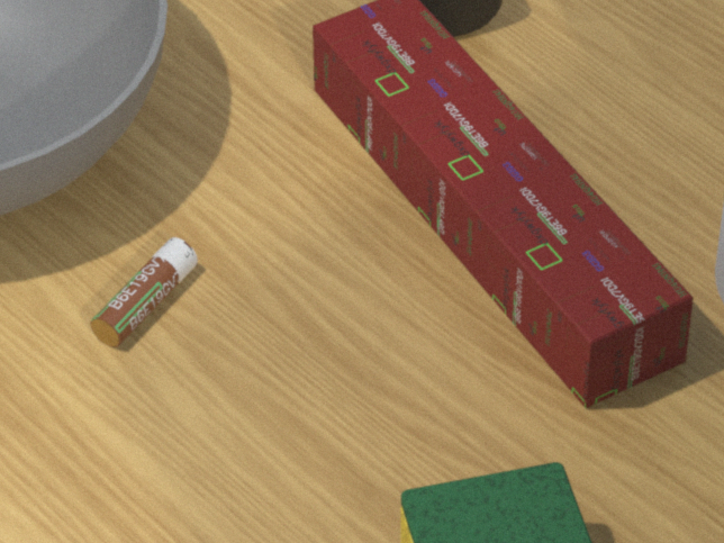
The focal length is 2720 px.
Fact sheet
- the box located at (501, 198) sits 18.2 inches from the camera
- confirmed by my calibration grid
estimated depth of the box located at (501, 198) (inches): 18.2
